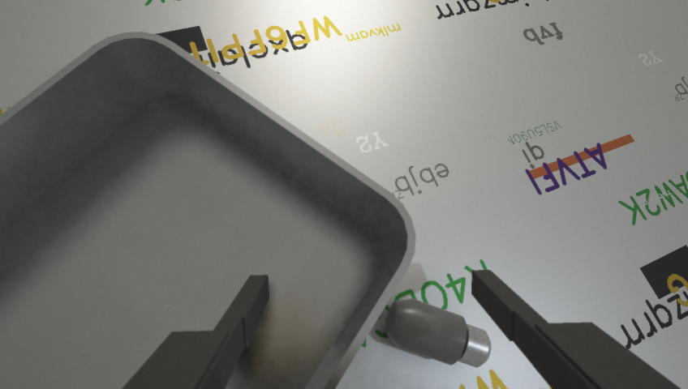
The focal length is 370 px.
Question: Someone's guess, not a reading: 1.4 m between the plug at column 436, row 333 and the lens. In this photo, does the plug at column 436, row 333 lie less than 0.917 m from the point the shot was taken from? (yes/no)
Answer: yes

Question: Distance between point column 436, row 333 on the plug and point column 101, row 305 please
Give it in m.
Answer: roughly 0.14 m

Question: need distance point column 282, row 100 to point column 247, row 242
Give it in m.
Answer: roughly 0.082 m

